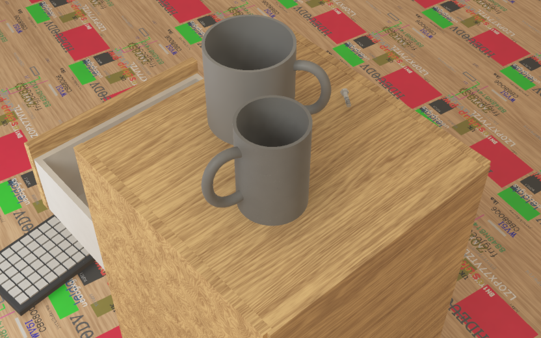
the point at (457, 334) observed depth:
1.235 m
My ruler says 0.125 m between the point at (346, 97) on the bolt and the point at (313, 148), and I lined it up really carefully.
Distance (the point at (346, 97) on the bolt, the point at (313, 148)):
0.125 m
